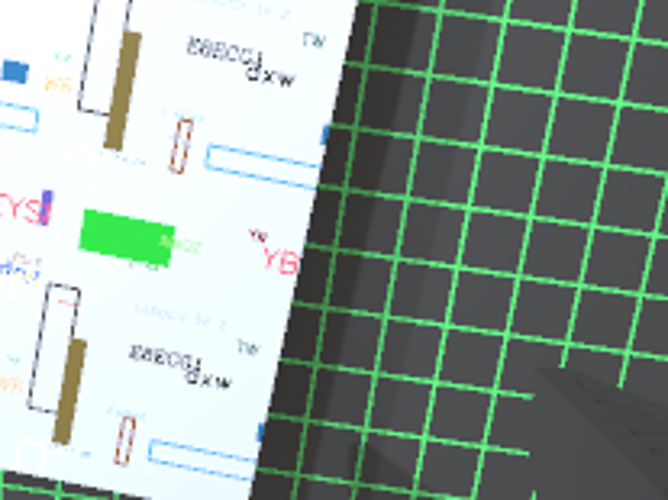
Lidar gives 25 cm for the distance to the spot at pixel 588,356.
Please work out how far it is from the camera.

25 cm

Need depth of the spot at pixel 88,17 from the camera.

about 19.9 cm

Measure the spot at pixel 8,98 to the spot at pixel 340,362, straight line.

about 10 cm

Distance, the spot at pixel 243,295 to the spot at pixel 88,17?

about 6.6 cm

